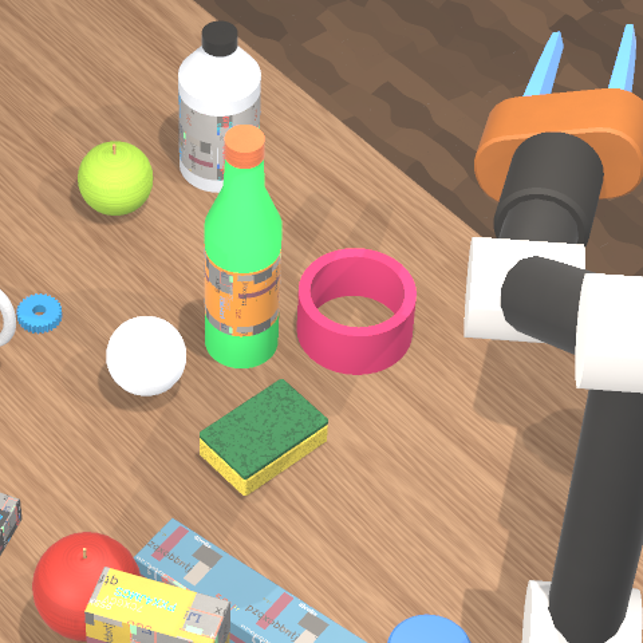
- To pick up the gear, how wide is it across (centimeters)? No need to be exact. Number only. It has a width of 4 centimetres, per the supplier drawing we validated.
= 4
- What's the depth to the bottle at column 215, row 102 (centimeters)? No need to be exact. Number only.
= 220
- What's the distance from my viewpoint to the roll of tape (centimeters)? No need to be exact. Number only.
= 219
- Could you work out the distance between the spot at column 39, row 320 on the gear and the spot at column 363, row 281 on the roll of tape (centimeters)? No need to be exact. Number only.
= 31
